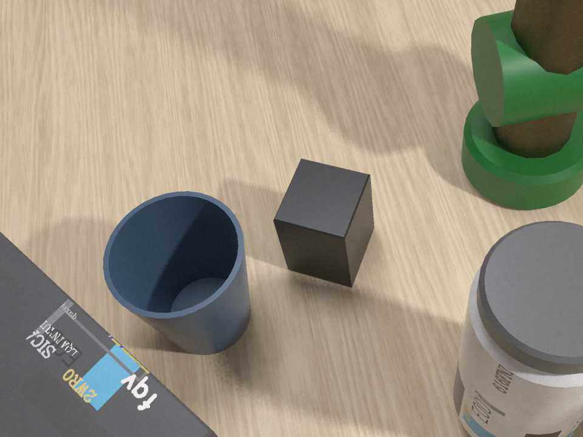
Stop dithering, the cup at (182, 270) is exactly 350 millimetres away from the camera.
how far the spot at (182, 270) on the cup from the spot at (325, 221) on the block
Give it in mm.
approximately 80 millimetres
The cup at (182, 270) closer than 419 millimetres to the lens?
yes
